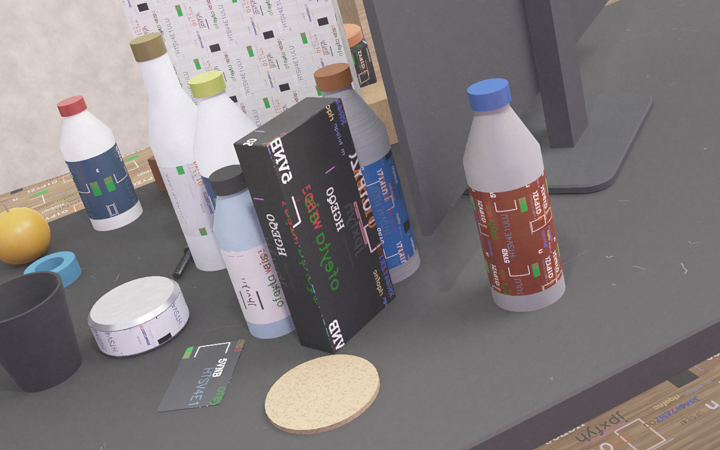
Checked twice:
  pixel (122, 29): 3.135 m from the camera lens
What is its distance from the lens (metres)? 3.135 m.
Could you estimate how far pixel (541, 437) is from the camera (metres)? About 0.634 m.
